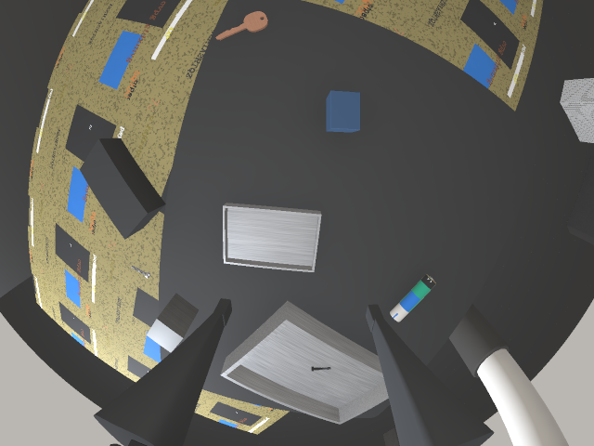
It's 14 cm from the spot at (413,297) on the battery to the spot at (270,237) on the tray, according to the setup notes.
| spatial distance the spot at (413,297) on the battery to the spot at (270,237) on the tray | 14 cm |
